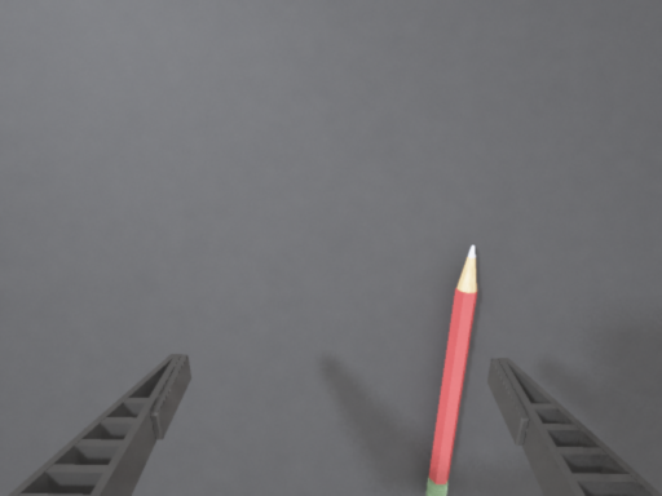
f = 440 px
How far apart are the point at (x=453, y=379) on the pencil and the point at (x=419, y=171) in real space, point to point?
10.6 cm
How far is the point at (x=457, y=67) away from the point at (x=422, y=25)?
2.4 cm
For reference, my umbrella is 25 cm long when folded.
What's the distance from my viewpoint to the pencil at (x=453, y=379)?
22.5 cm
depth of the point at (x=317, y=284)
22.2 cm
